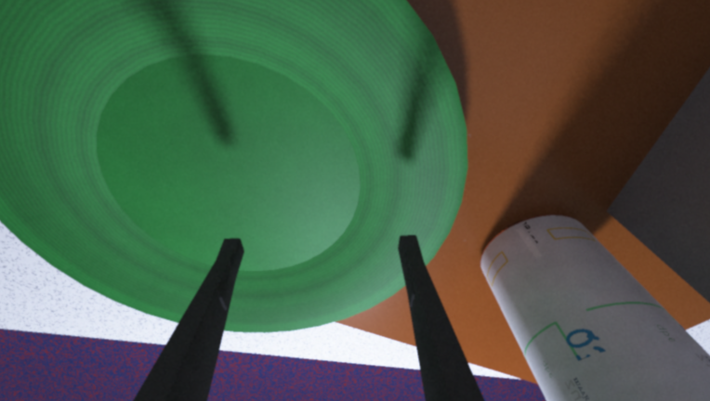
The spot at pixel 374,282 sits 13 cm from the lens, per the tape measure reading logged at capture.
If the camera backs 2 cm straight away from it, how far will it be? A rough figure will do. 15 cm
